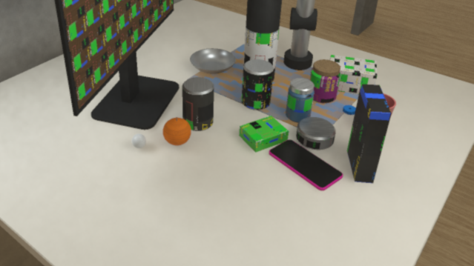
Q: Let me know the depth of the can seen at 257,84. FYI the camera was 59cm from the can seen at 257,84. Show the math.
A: Distance ≈ 59.0 cm (your figure)
So the depth is 59.0 cm.
